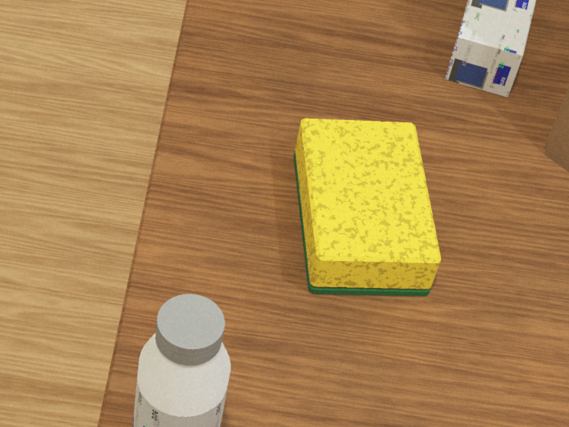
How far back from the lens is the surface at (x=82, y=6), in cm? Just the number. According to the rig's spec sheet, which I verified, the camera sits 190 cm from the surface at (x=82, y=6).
190
